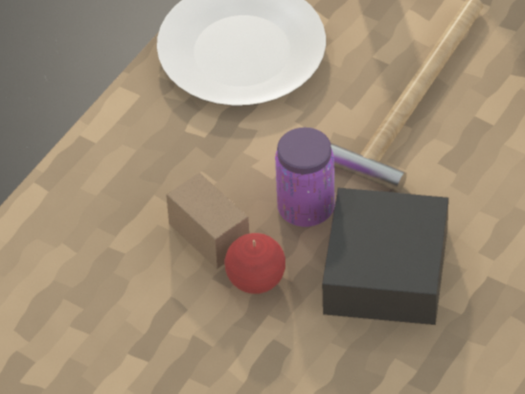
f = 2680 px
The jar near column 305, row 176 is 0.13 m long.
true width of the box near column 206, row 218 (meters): 0.1
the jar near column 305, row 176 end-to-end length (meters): 0.13
